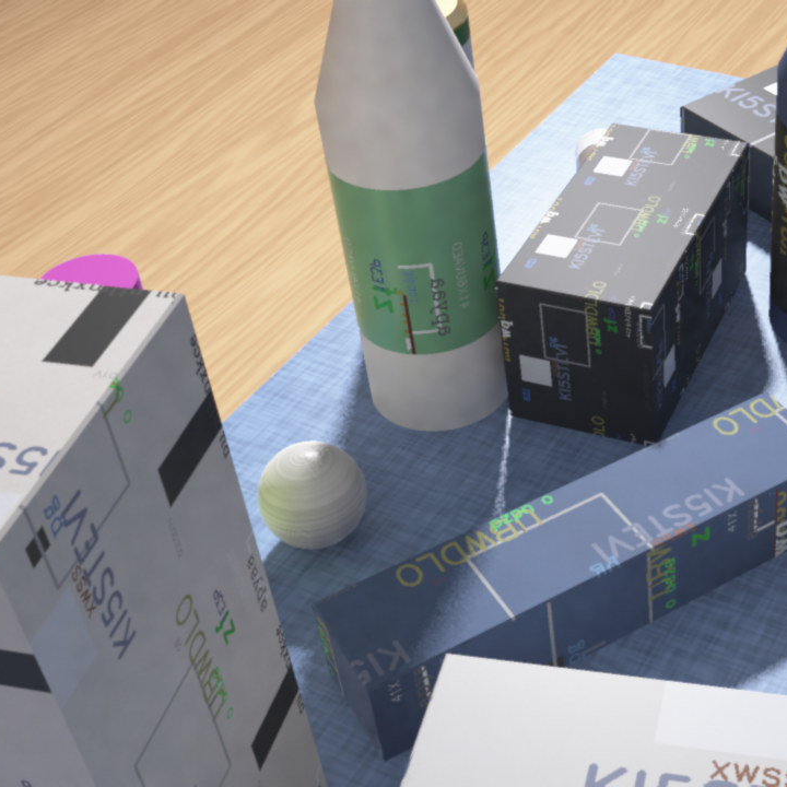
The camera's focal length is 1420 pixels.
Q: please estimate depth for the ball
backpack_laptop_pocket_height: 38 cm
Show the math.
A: Actual span ≈ 3.8 cm
Opposite edges: (258, 495), (366, 495)
Span in pixels = 366 - 258 = 108 px
Depth = focal length * actual span / span in pixels = 1420 * 3.8 / 108 = 50.0 cm
